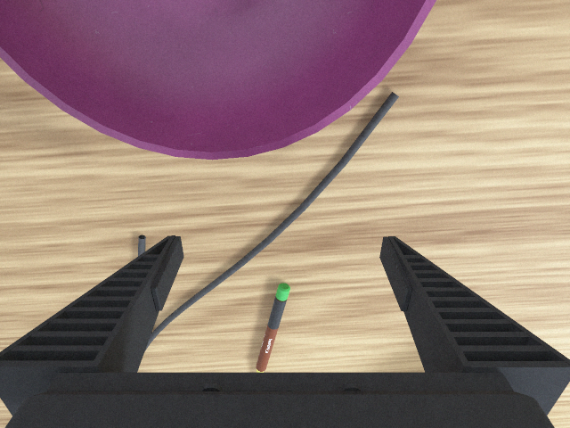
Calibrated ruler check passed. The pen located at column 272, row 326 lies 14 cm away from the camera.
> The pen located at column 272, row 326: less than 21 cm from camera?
Yes.
